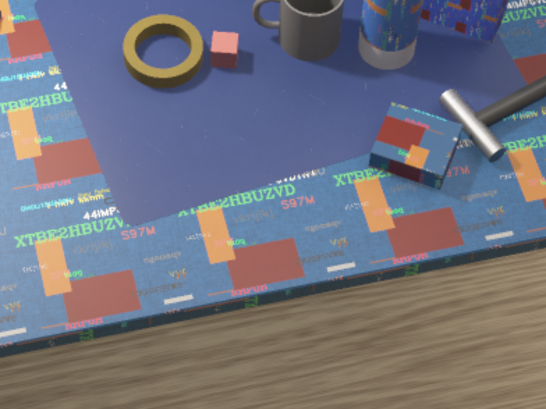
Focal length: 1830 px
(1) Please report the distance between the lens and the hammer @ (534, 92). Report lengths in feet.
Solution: ~7.8 feet
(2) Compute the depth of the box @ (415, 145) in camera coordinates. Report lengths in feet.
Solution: ~7.6 feet
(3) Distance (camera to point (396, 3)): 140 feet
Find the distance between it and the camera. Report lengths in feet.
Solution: It looks closer to 7.6 feet, so I'd double-check that 140 feet.
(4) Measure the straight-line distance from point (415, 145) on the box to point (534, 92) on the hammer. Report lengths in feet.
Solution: ~0.6 feet
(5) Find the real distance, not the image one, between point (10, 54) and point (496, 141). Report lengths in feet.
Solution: ~2.1 feet
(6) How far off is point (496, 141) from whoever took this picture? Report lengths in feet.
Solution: ~7.7 feet
